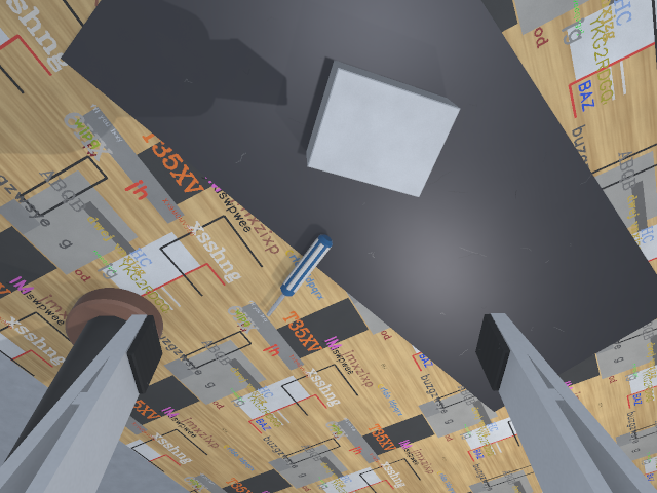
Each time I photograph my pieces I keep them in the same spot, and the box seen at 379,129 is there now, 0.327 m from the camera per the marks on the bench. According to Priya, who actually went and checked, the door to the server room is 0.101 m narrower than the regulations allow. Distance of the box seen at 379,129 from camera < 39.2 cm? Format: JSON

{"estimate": true}

